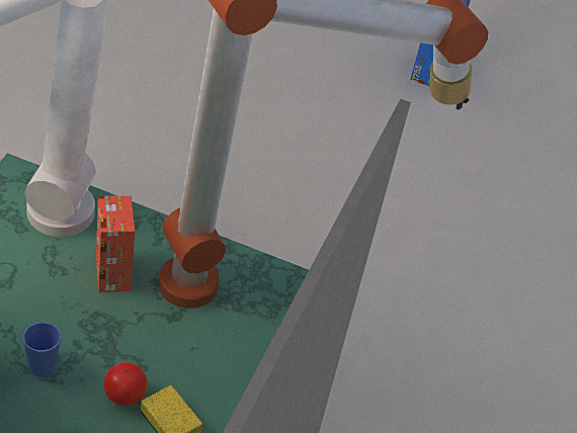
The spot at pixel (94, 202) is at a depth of 2.4 m.
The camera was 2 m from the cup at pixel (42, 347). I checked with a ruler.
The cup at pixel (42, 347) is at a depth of 2 m.
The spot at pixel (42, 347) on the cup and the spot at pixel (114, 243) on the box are 0.2 m apart.
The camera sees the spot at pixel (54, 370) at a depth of 2 m.
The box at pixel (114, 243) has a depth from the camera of 2 m.
